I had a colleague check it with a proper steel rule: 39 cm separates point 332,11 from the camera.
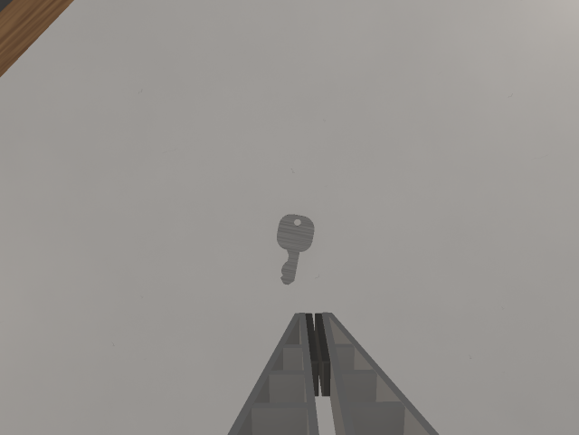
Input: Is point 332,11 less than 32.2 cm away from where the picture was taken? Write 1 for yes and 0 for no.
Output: 0
